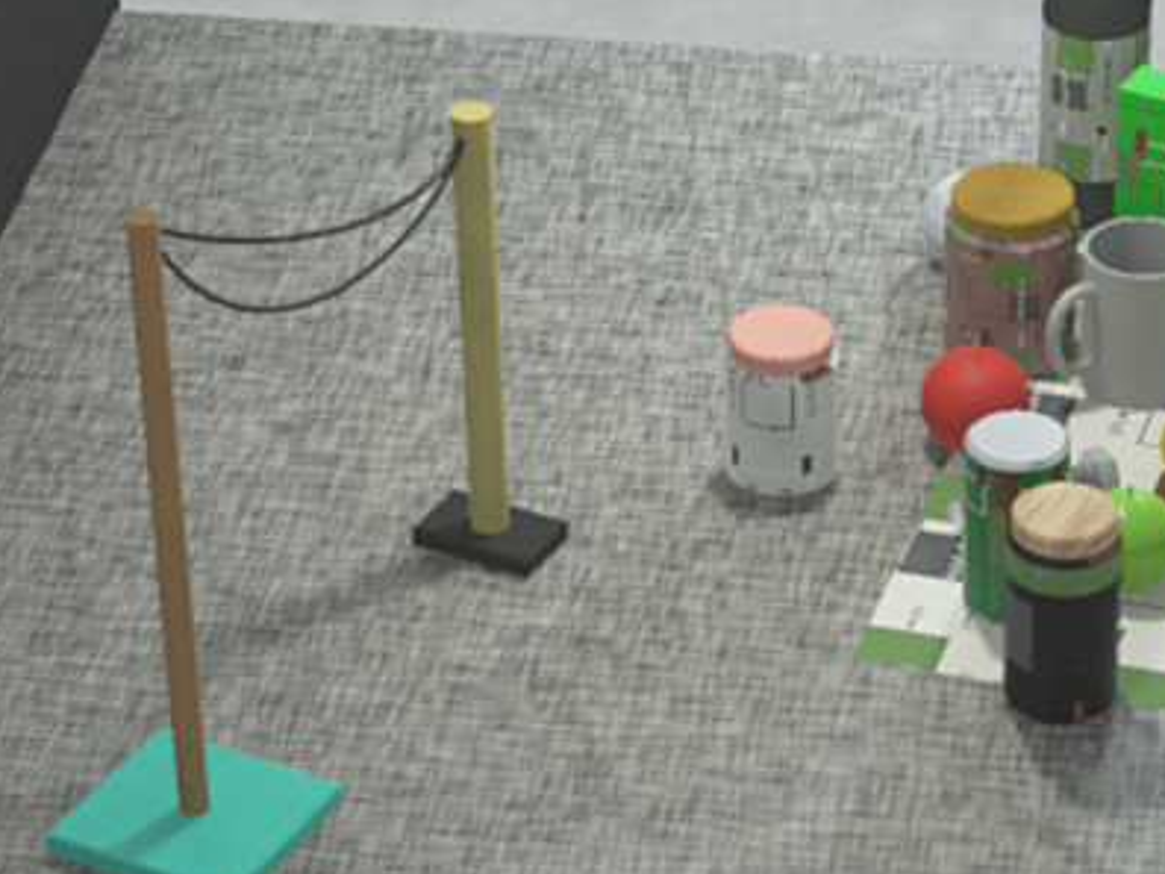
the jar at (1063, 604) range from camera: 3.13 m
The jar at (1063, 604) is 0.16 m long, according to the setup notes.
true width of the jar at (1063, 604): 0.07 m
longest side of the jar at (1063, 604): 0.16 m
